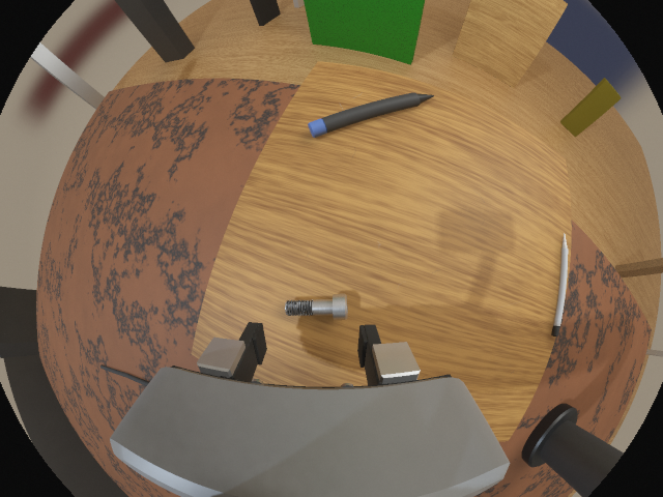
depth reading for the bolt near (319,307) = 14.6 cm.
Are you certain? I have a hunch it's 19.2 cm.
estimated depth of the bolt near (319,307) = 14.6 cm.
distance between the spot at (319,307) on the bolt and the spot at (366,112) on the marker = 16.6 cm.
